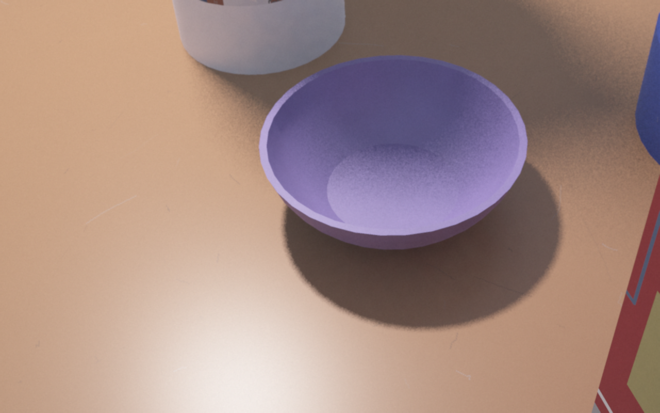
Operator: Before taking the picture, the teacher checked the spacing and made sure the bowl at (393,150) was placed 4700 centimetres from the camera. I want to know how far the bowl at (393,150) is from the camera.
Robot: About 39.4 centimetres, going by the photo. Is 4700 centimetres a typo?
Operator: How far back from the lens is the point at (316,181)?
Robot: 38 centimetres
